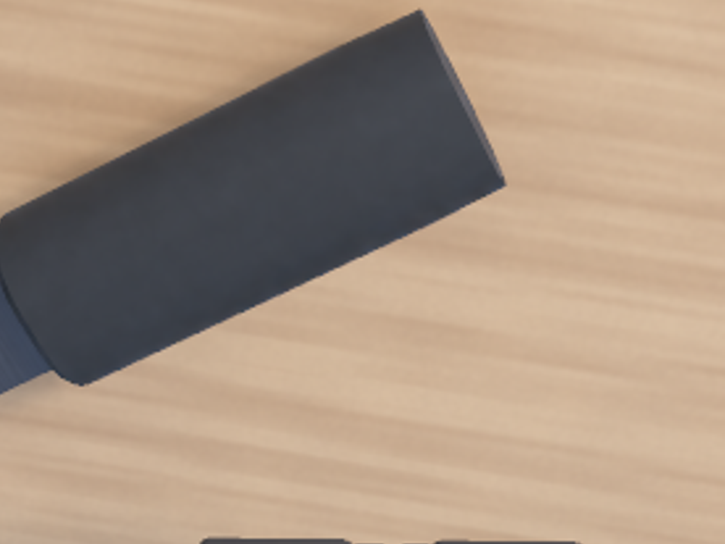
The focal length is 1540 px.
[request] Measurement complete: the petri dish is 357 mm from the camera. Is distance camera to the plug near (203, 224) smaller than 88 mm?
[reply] No.
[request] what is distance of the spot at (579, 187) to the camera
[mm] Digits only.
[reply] 119
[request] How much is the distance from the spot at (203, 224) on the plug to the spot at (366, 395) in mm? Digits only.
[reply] 26
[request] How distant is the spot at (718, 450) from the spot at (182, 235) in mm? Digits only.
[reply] 50
